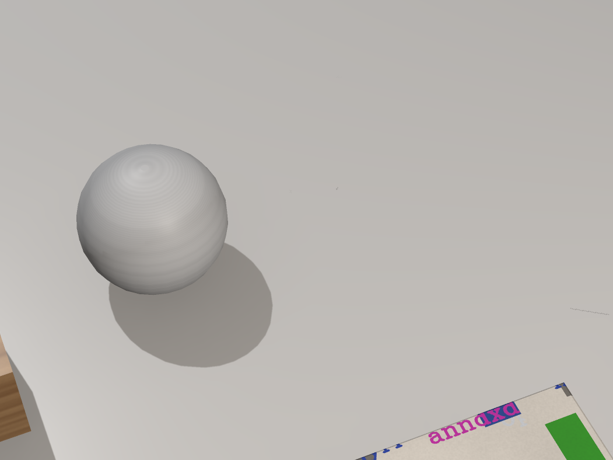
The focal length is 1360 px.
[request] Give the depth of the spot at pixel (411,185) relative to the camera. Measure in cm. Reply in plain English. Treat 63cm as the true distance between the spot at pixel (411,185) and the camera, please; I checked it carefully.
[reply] The depth at the spot at pixel (411,185) is 63 centimetres.
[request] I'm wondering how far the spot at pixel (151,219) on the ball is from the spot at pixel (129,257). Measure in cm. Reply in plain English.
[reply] The spot at pixel (151,219) on the ball and the spot at pixel (129,257) are 1.8 centimetres apart.
